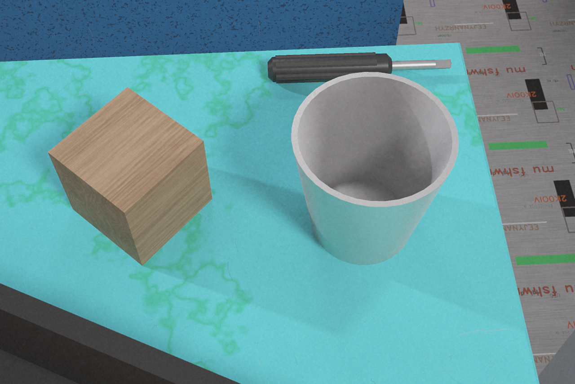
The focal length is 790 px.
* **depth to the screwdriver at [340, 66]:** 19.1 inches.
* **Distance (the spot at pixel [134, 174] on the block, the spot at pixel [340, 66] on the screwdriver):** 6.2 inches.
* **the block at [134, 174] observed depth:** 15.5 inches.
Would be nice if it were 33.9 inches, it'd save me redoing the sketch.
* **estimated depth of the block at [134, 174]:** 15.5 inches.
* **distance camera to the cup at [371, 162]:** 17.4 inches.
